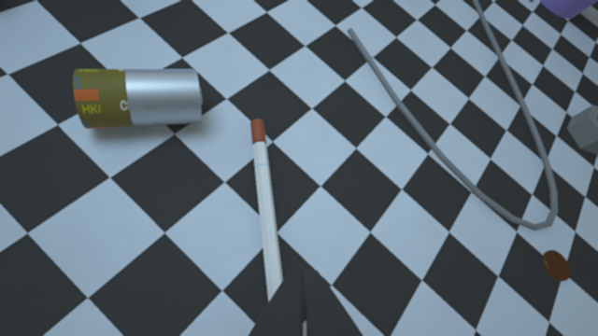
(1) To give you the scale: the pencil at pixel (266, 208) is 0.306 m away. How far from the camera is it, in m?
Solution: 0.306 m.
